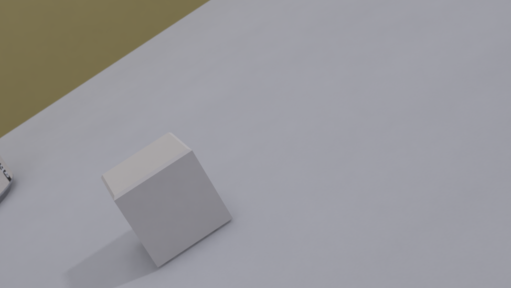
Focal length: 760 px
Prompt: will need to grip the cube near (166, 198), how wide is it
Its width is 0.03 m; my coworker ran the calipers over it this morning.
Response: 0.03 m

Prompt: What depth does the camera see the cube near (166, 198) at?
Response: 0.25 m

